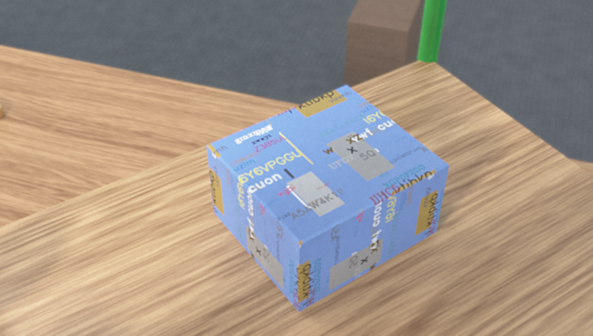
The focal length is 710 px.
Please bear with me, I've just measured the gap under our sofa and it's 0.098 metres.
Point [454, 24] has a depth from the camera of 2.568 metres.
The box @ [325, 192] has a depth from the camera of 0.238 metres.
